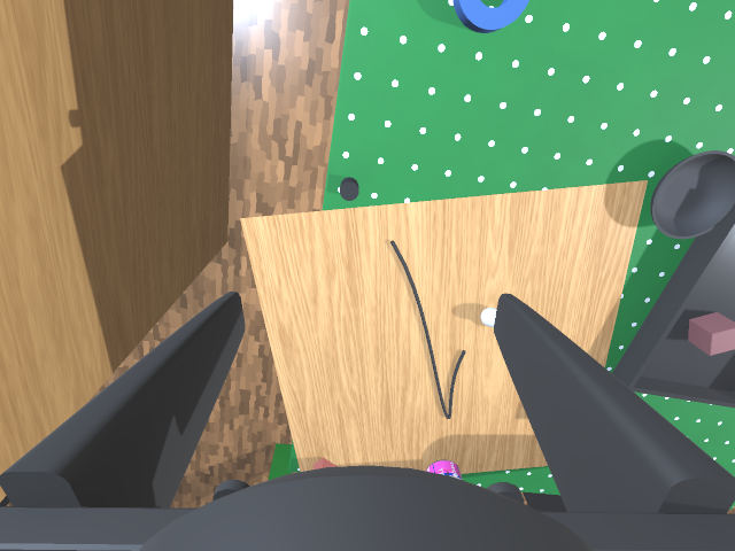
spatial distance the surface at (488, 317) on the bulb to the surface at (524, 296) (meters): 0.055
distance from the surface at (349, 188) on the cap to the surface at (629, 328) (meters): 0.408
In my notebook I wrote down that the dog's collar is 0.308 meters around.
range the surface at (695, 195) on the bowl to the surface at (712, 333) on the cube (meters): 0.172
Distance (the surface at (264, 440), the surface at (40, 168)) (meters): 1.616
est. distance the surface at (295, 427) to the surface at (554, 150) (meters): 0.481
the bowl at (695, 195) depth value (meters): 0.412
